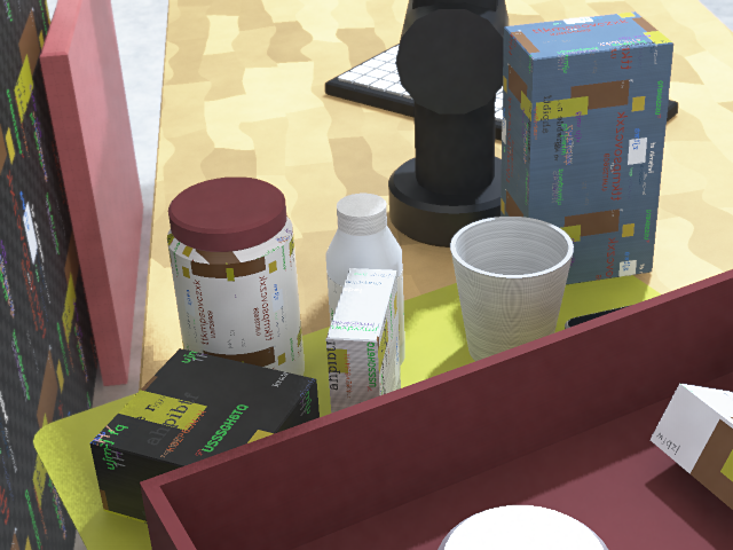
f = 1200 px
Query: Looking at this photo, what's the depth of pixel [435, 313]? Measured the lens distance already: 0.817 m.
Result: It's 0.817 m away.
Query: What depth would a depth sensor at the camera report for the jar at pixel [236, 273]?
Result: 0.679 m.
